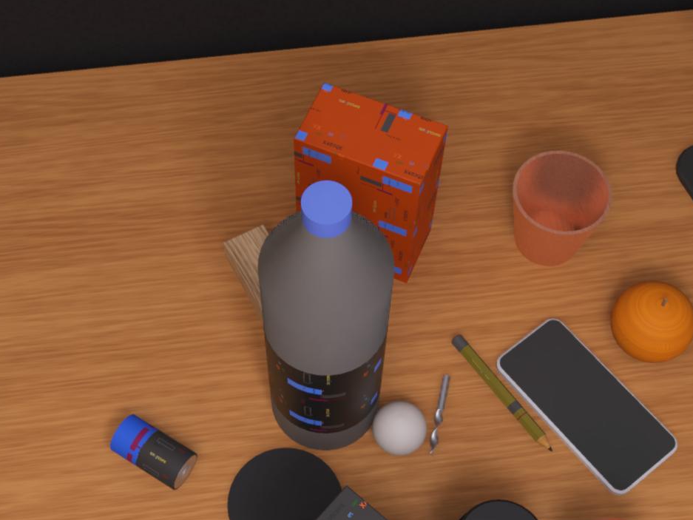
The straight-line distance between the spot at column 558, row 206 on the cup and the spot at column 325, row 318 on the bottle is 37 centimeters.
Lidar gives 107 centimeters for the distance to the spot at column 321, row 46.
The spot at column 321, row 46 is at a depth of 107 centimeters.
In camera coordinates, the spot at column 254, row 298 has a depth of 92 centimeters.
